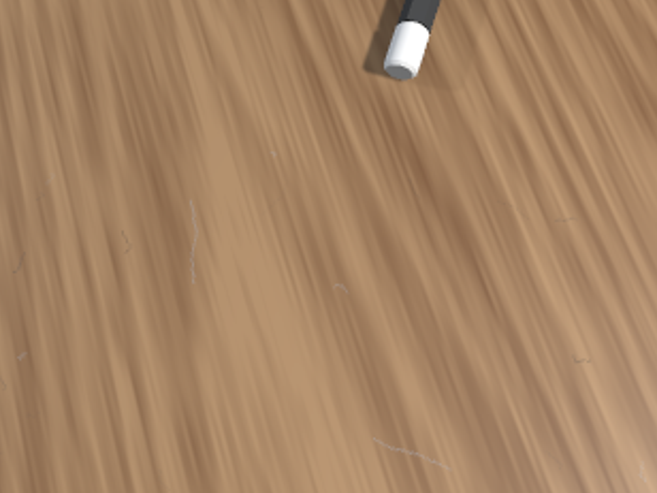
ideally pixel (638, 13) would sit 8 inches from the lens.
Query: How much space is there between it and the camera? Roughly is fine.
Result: 11 inches
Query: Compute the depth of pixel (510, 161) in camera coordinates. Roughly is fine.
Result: 11 inches
